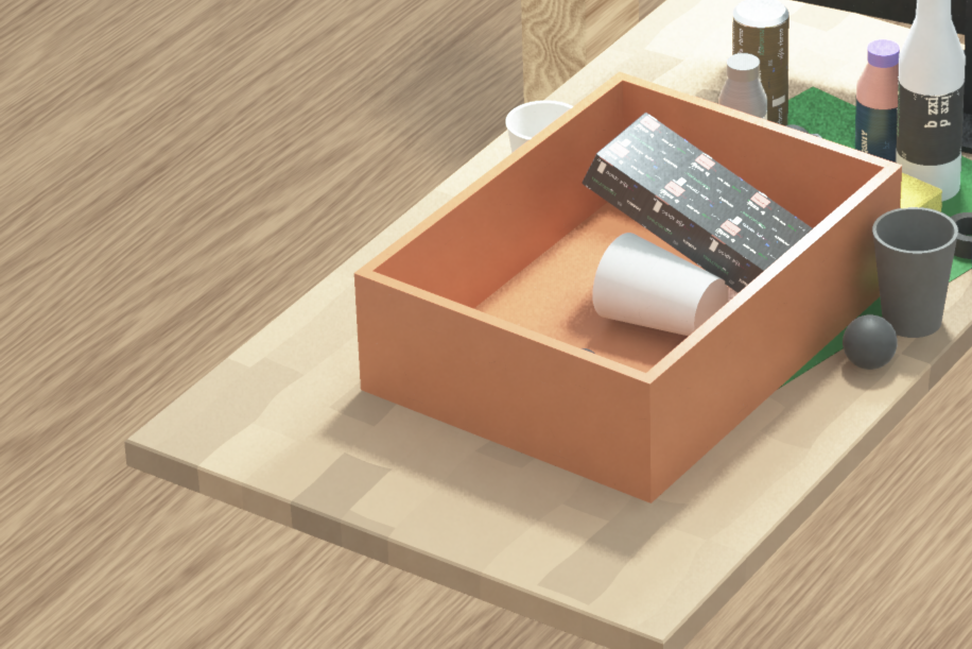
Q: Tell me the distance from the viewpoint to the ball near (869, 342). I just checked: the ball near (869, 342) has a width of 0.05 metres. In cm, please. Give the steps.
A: Physical size: about 5.0 cm (given)
Edge pixels: (843, 342), (897, 342)
Apparent size = 897 - 843 = 54 px
Focal length: about 3980 px
Depth = focal length * physical size / apparent size = 3980 * 5.0 / 54 = 368.5 cm
